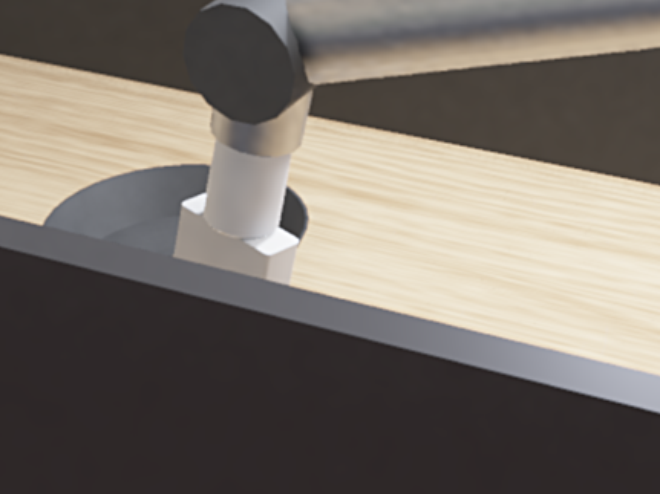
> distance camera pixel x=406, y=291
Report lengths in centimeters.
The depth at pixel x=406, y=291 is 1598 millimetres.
159.8 cm
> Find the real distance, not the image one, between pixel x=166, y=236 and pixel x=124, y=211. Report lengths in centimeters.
5.1 cm
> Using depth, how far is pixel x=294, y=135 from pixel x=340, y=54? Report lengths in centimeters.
9.3 cm
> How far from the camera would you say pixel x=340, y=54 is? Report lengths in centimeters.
114.6 cm
